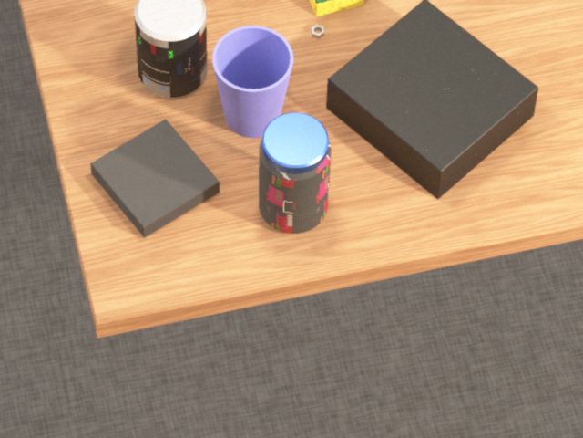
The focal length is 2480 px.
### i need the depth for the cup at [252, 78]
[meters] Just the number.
2.62

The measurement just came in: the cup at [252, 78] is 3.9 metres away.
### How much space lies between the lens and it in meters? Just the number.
3.9

